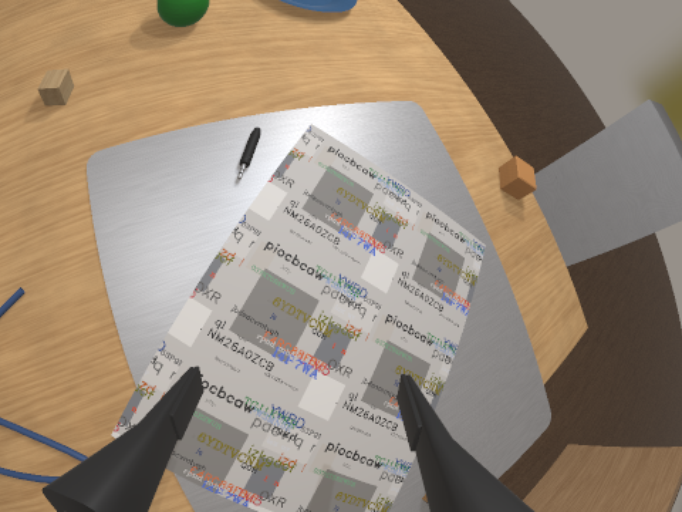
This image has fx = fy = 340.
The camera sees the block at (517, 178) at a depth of 34 cm.
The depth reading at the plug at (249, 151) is 25 cm.
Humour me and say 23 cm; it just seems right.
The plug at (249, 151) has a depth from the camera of 25 cm.
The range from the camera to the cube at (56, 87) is 19 cm.
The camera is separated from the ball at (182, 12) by 24 cm.
